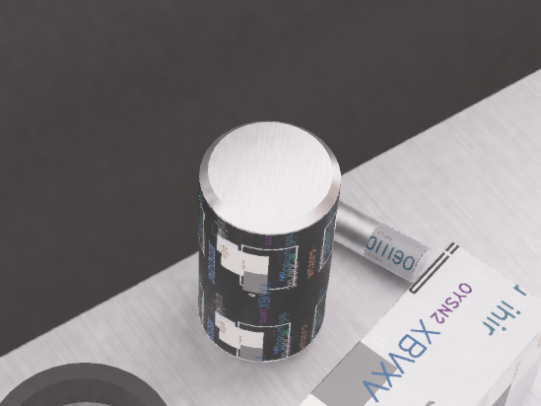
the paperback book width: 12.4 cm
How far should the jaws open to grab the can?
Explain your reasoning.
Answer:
Distance from the camera ≈ 75.1 cm
Endpoints: (199, 241), (333, 242)
Apparent size = √((333 - 199)² + (242 - 241)²) = 134 px
Focal length ≈ 1570 px
Real size = distance from the camera · apparent size / focal length = 75.1 · 134 / 1570 = 6.4 cm
